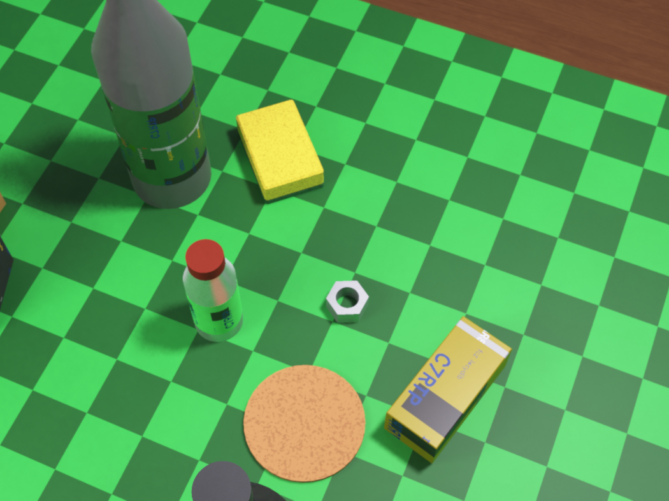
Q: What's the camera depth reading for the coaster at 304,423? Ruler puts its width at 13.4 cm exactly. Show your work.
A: Real size ≈ 13.4 cm, as given
Endpoints: (244, 423), (364, 423)
Size in the image = 364 - 244 = 120 px
Focal length ≈ 1010 px
Distance = focal length * real size / size in the image = 1010 * 13.4 / 120 = 112.8 cm
